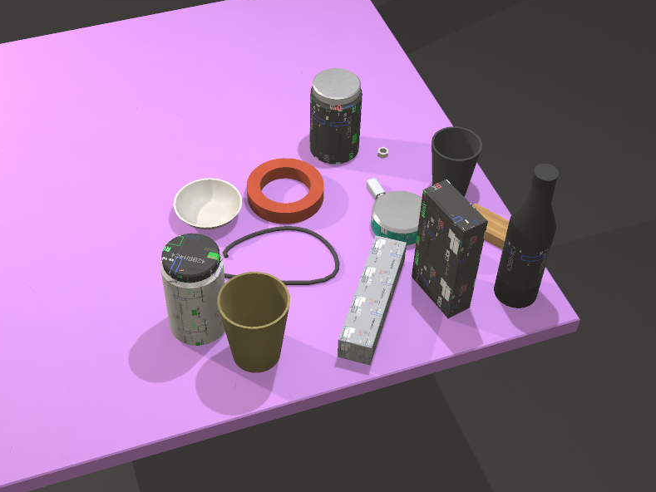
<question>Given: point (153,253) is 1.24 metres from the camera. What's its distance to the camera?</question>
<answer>1.24 metres</answer>
